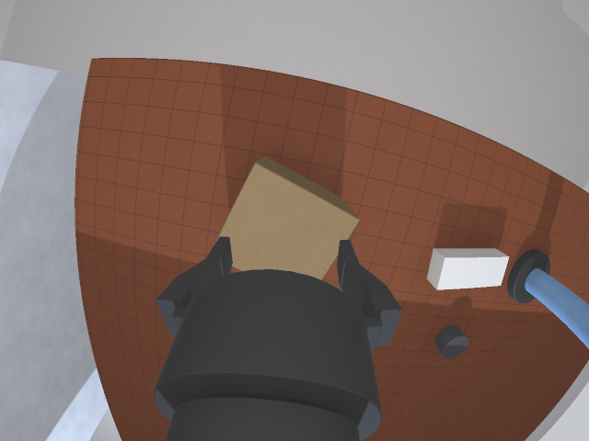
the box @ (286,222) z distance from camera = 23 centimetres
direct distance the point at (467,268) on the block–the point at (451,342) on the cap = 12 centimetres
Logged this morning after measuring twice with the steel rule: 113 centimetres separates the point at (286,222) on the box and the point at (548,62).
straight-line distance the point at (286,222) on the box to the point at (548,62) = 113 centimetres
